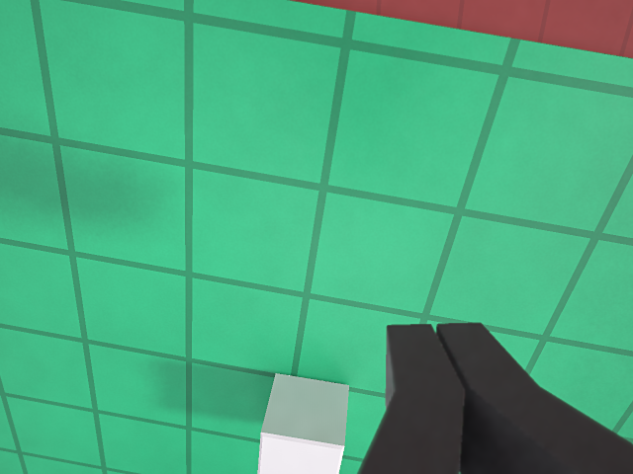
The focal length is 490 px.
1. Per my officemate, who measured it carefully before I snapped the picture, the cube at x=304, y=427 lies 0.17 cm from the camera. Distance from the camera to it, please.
Roughly 0.174 m. The 0.17 cm figure must have the wrong number or unit.
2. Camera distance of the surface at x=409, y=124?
Depth: 0.139 m.
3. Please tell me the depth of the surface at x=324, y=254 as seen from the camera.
Its depth is about 0.164 m.
